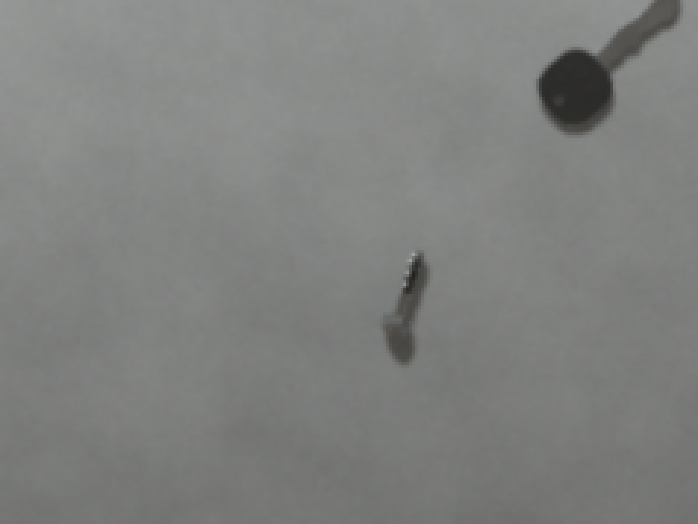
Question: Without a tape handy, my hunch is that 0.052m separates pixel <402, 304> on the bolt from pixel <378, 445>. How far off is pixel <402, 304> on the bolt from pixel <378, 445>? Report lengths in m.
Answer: 0.06m

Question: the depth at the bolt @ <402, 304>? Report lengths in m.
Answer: 0.324m

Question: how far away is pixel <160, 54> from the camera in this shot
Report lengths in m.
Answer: 0.309m

